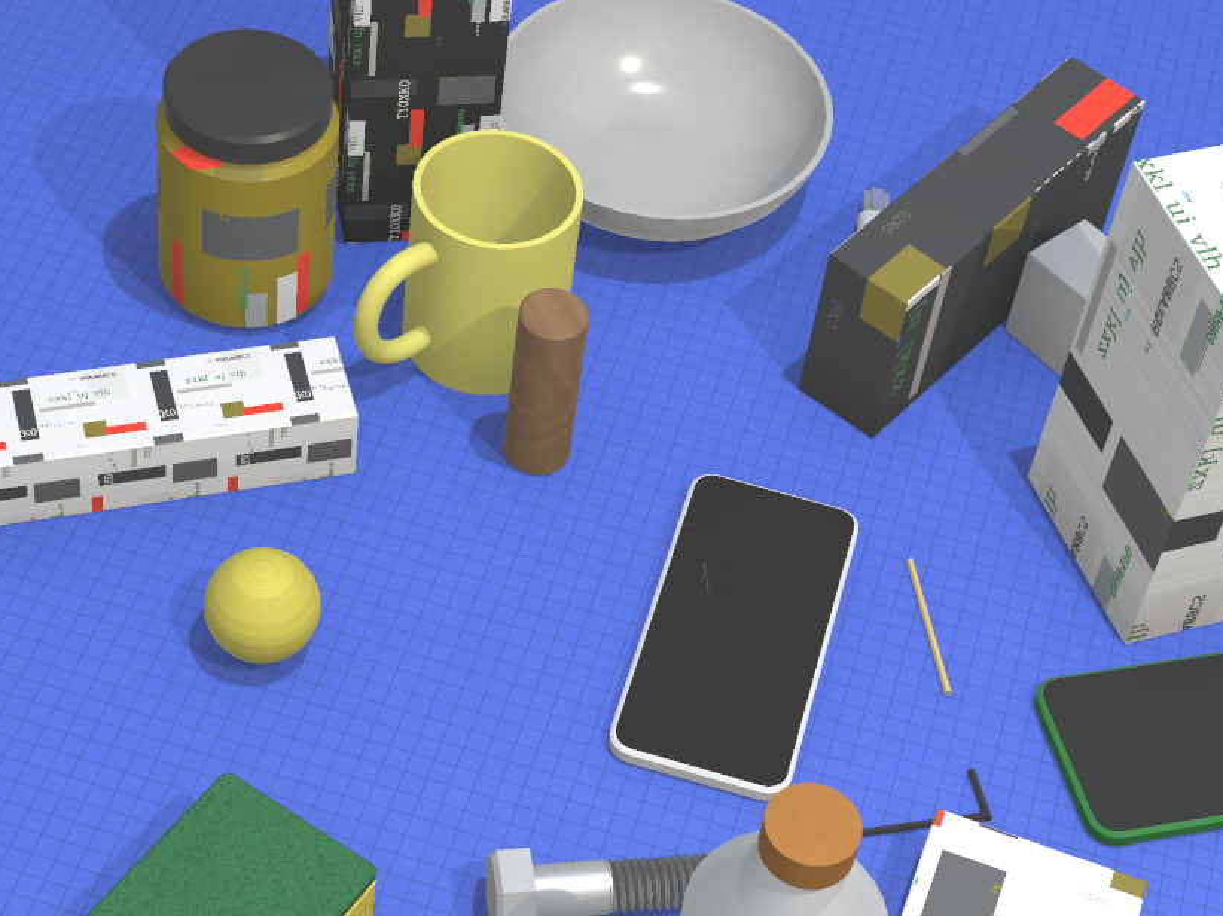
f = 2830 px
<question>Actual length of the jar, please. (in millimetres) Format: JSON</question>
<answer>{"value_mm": 124}</answer>
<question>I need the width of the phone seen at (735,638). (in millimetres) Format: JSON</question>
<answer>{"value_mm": 70}</answer>
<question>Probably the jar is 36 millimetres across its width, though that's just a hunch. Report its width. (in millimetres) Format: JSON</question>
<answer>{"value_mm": 73}</answer>
